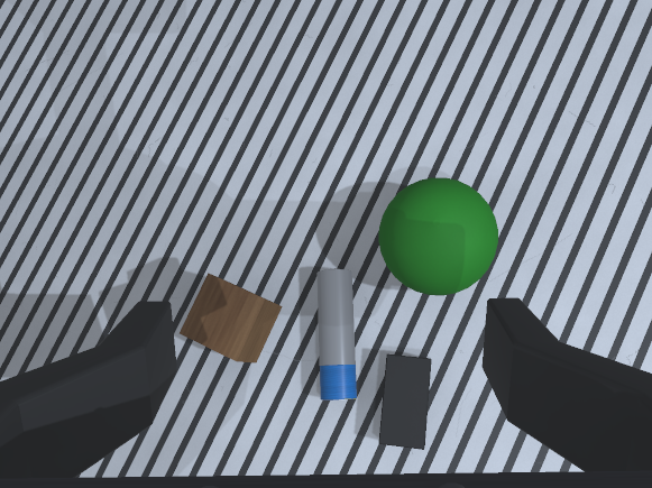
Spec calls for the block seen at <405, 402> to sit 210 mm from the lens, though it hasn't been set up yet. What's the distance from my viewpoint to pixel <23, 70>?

404 mm

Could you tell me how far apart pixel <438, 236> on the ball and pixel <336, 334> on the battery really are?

76 mm

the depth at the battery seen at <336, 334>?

314 mm

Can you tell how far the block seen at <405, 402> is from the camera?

304 mm

